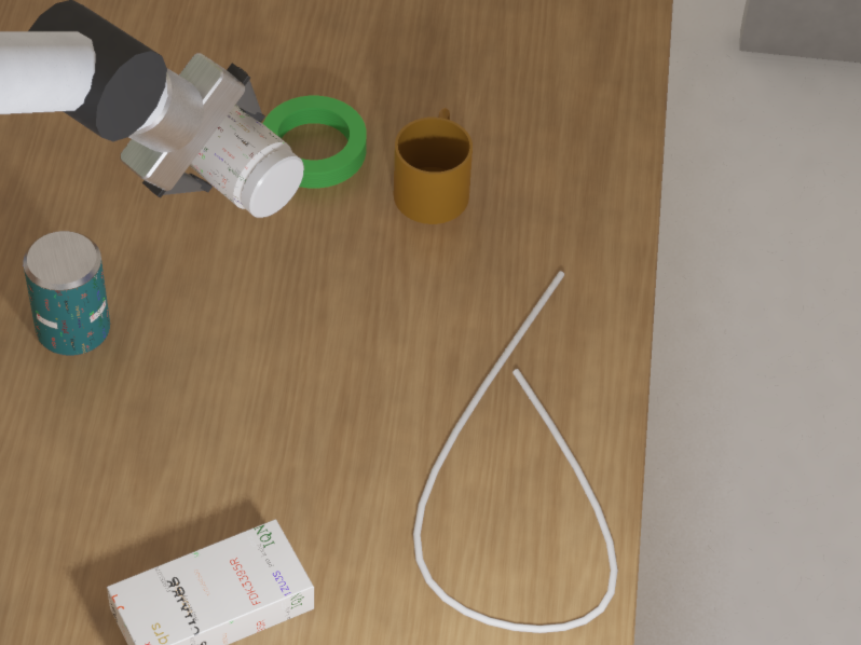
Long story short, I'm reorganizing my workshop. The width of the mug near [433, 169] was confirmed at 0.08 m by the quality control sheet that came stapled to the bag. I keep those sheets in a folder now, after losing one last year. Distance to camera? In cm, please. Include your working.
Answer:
True span ≈ 8.0 cm, as given
Endpoints: (394, 166), (470, 166)
Apparent span = 470 - 394 = 76 px
Focal length ≈ 2190 px
Depth = focal length × true span / apparent span = 2190 × 8.0 / 76 = 230.5 cm
